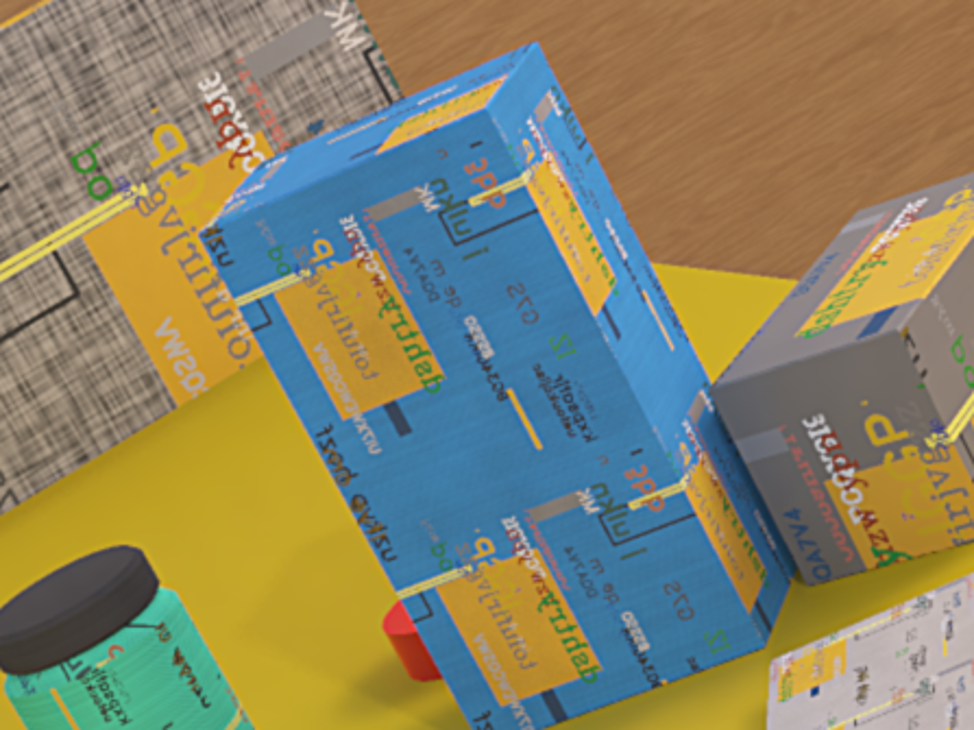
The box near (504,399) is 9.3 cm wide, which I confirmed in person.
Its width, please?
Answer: 9.3 cm
